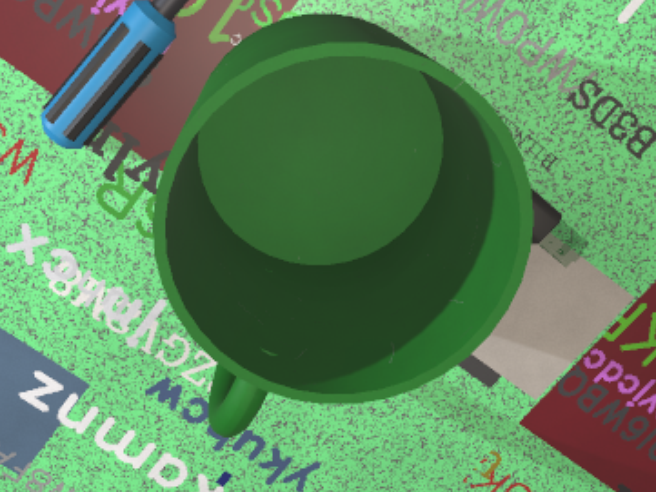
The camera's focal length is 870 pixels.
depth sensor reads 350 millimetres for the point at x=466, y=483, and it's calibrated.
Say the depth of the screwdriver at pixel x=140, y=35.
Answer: 269 millimetres
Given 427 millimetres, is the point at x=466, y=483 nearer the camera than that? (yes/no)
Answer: yes
